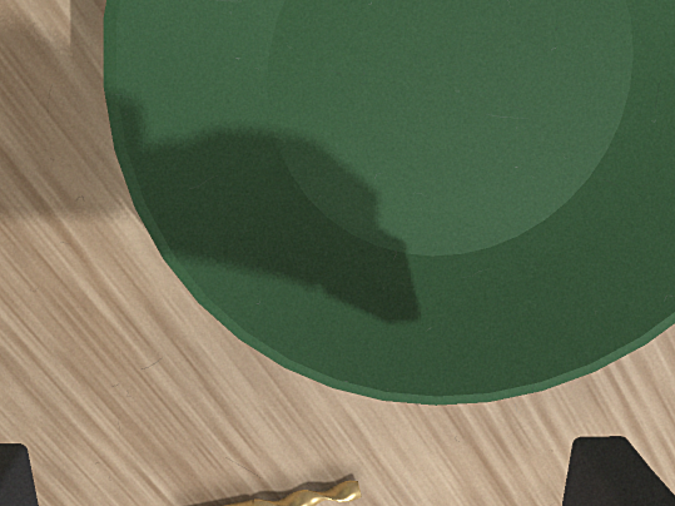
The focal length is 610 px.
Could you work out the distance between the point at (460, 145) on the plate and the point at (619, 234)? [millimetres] 51 mm
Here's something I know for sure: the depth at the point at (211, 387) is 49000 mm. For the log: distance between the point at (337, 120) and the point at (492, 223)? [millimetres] 55 mm
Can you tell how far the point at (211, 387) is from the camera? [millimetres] That 49000 mm doesn't fit this picture. I'd estimate 198 mm.
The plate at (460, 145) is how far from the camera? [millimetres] 172 mm
